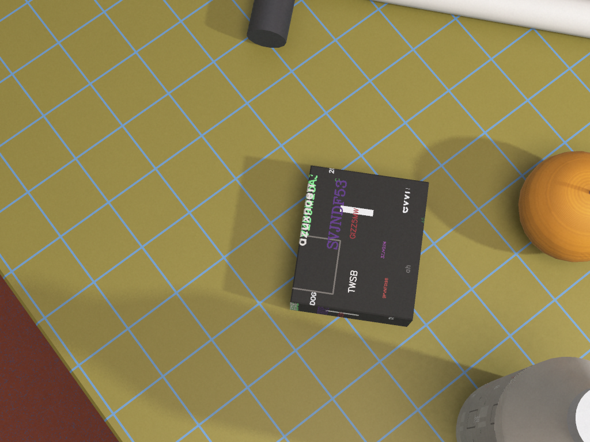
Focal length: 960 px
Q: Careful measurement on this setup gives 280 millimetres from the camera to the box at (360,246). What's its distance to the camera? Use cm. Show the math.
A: Distance = 28.0 cm (your figure)
No estimate is needed, so the answer is 28.0 cm.
